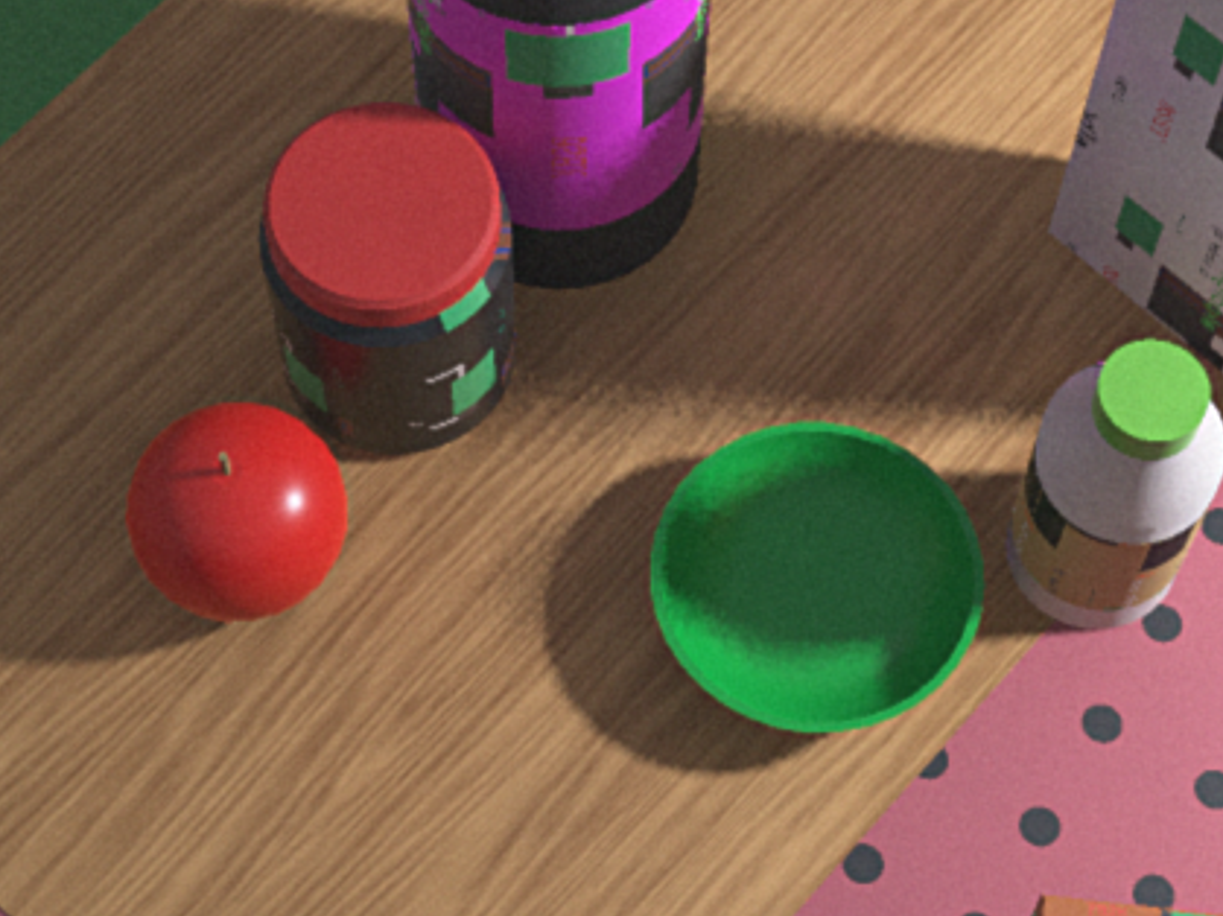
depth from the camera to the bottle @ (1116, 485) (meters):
0.84
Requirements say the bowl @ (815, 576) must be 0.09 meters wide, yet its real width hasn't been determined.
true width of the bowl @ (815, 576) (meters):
0.1
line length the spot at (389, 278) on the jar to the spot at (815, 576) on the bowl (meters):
0.16
